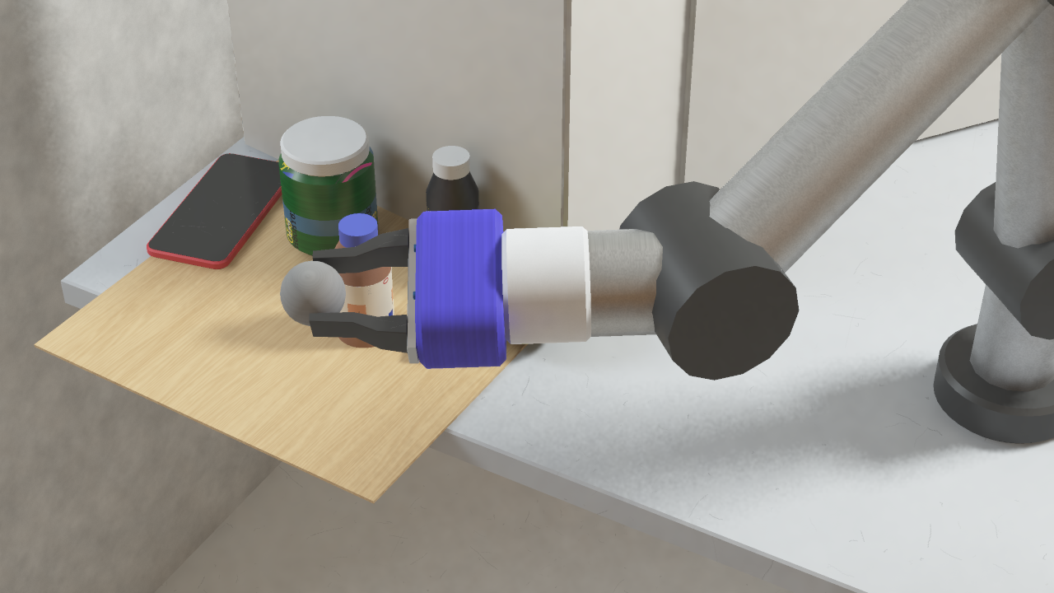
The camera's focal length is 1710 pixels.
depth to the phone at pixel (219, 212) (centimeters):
149
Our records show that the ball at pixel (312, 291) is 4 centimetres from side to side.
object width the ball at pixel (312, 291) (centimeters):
4
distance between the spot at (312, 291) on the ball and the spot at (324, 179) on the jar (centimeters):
41
